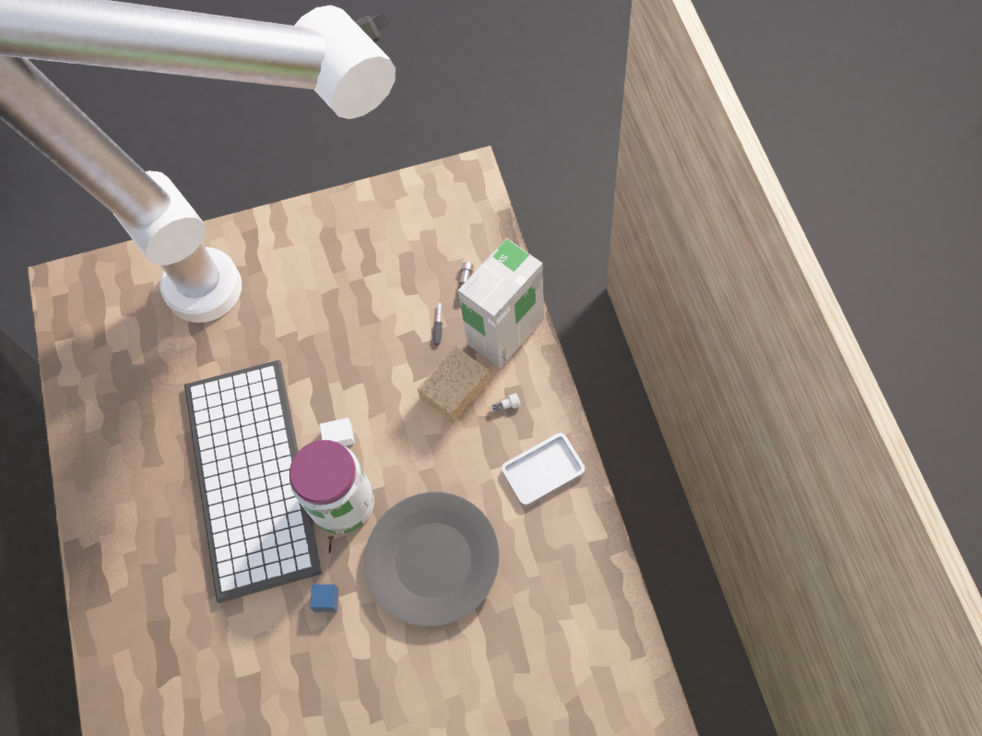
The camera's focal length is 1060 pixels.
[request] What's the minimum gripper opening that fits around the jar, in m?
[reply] 0.08 meters
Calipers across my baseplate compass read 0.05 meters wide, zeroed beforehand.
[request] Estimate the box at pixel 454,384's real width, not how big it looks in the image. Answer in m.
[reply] 0.08 meters
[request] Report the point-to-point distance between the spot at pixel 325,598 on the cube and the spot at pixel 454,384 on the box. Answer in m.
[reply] 0.31 meters
